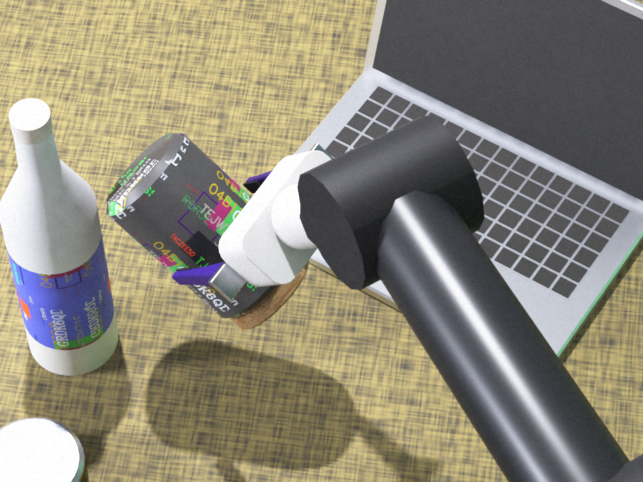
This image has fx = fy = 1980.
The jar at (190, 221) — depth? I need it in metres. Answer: 1.498
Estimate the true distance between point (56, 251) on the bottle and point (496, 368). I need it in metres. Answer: 0.498
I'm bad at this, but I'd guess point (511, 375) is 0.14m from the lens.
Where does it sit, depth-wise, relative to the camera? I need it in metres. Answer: 1.13
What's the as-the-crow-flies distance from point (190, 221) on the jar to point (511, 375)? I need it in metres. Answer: 0.432
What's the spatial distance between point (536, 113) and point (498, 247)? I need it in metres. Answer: 0.13
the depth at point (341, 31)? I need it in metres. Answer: 1.896
